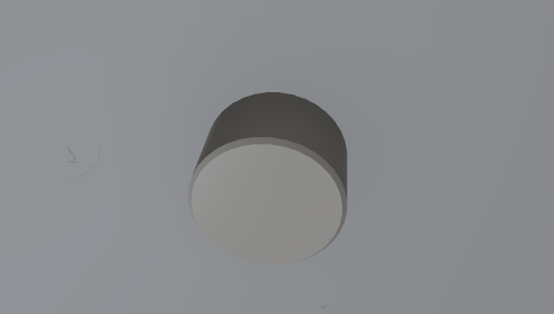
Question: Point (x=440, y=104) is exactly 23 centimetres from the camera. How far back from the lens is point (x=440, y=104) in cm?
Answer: 23 centimetres

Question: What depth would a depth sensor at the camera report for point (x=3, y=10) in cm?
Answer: 22.9 centimetres

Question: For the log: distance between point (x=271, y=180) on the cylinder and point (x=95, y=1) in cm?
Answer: 9.1 centimetres

